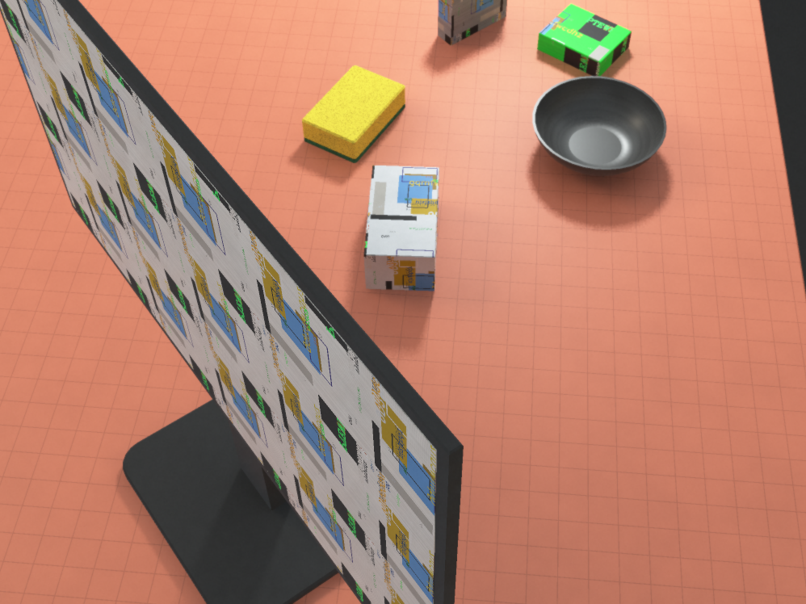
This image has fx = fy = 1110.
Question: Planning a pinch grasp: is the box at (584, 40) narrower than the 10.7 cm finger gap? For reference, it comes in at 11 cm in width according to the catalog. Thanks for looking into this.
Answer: Nope.

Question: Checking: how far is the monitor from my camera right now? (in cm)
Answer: 82.4

